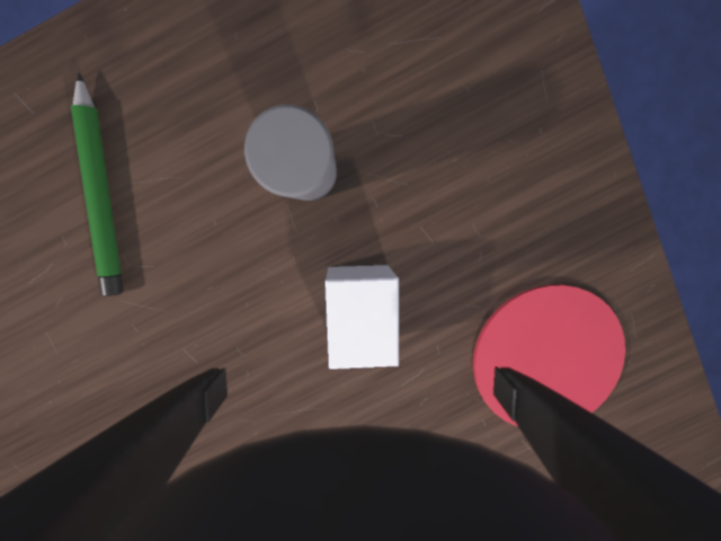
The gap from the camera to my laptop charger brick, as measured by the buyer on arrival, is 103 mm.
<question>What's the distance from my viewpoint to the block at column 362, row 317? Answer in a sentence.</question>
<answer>Seen from the camera, the block at column 362, row 317 lies at a depth of 179 mm.</answer>
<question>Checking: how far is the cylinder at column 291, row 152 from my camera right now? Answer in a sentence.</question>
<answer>The depth at the cylinder at column 291, row 152 is 127 mm.</answer>
